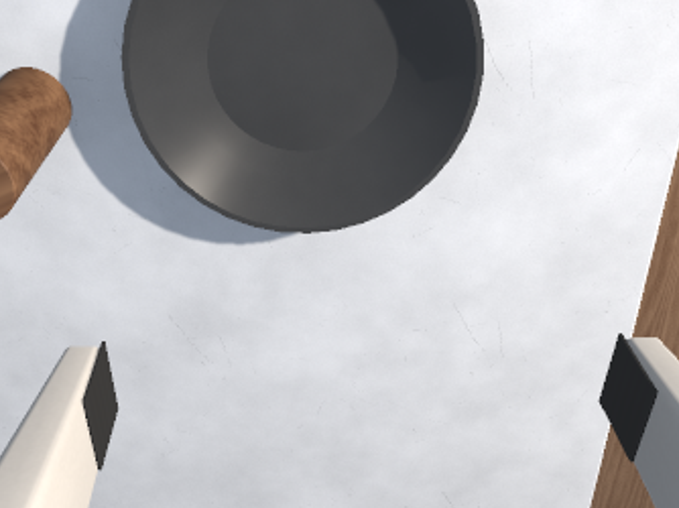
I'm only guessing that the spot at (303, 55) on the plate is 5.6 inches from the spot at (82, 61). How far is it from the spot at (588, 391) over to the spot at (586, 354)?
1.2 inches

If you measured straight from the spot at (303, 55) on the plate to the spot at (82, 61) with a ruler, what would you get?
3.8 inches

